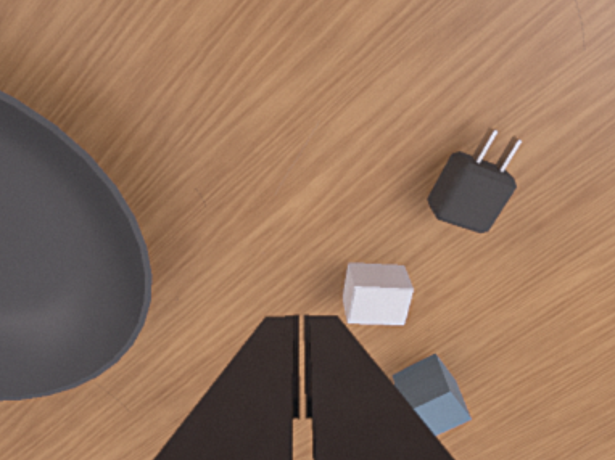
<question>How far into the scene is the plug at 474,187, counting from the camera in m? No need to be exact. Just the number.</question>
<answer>0.22</answer>
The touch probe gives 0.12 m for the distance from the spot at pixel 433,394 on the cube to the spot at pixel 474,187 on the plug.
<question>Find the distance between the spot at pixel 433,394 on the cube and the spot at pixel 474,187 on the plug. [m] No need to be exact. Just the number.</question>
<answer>0.12</answer>
